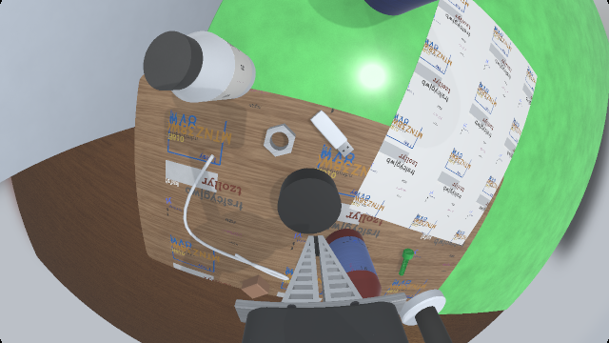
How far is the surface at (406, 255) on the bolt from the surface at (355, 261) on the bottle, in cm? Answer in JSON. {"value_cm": 10.2}
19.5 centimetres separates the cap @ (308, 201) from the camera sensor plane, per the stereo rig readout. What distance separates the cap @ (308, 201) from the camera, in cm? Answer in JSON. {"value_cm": 19.5}
